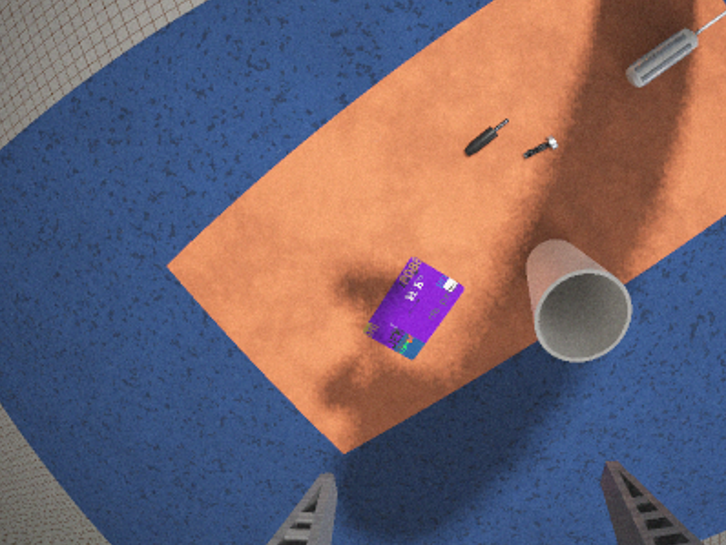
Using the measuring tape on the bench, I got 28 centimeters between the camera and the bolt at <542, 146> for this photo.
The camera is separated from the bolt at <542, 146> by 28 centimeters.
